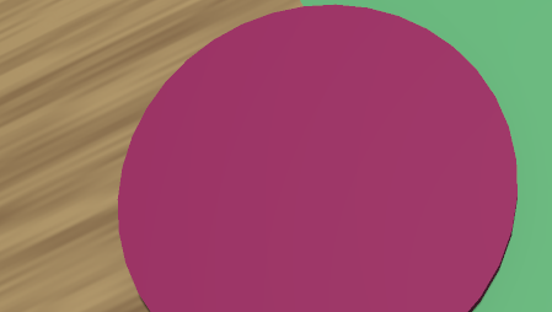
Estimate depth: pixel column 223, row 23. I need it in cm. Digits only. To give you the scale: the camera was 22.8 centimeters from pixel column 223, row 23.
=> 22.8
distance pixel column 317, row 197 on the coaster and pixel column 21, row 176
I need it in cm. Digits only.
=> 7.7
